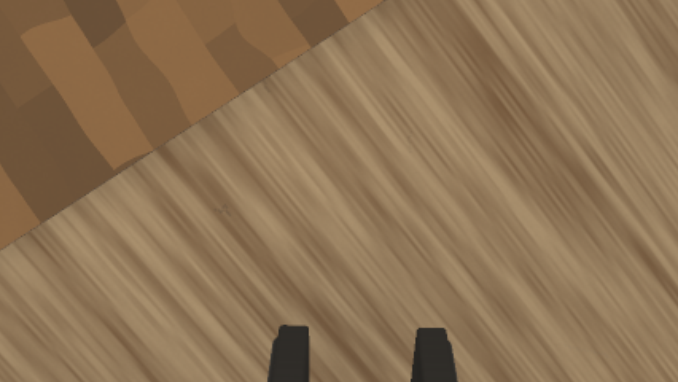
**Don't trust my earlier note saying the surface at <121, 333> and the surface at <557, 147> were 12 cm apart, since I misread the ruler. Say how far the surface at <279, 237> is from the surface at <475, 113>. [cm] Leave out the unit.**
5.5

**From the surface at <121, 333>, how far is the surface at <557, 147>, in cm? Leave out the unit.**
11.3

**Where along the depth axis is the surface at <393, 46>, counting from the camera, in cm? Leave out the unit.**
14.9

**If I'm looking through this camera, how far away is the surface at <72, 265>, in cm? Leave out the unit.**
14.9

